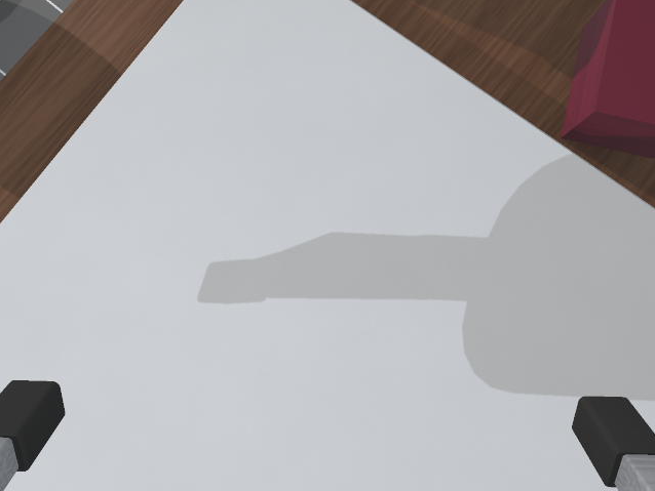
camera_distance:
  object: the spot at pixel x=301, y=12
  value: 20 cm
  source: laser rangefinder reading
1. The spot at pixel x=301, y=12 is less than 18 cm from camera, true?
no
